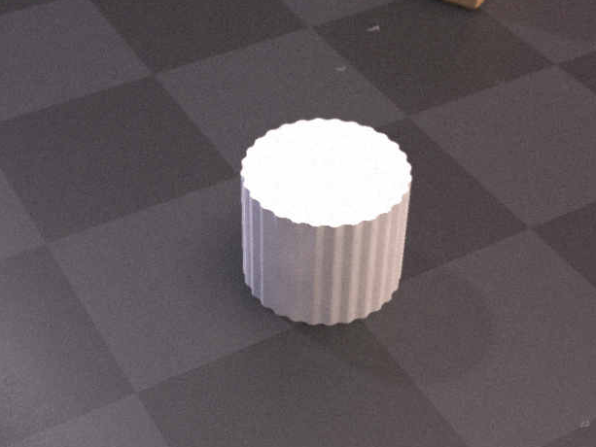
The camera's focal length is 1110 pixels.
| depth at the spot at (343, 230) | 211 mm |
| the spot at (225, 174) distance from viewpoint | 263 mm |
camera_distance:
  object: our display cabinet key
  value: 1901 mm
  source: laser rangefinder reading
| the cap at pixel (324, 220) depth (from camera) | 210 mm |
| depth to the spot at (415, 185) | 261 mm |
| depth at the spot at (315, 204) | 214 mm |
